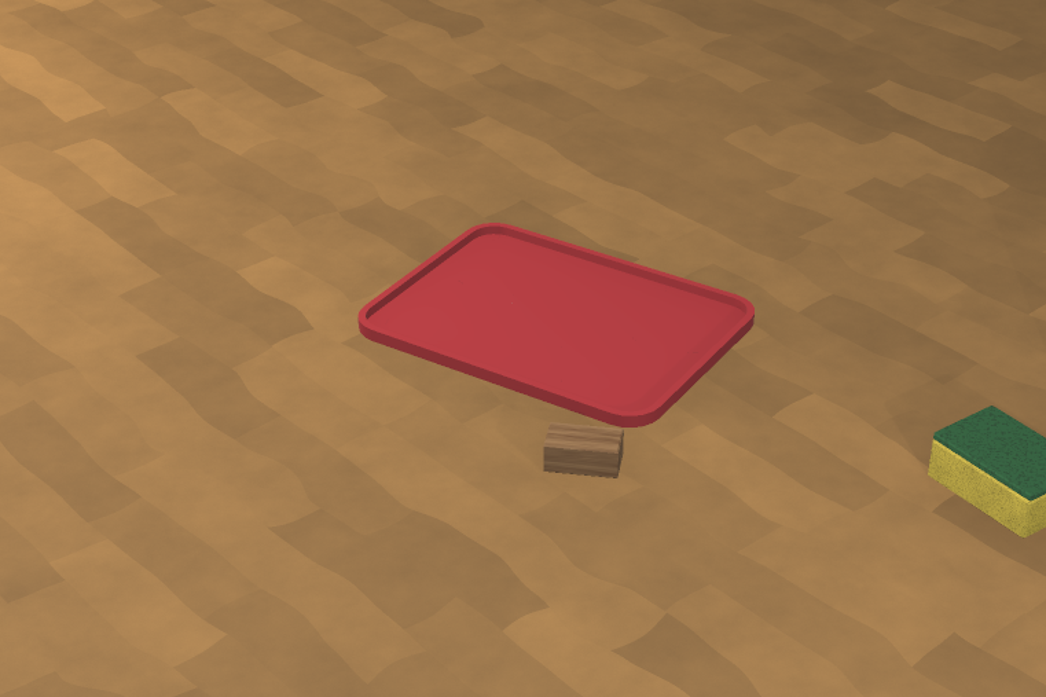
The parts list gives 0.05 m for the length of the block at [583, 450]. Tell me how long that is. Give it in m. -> 0.05 m
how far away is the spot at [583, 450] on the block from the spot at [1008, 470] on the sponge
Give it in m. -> 0.26 m
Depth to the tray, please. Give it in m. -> 1.37 m
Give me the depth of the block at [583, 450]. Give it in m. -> 1.21 m
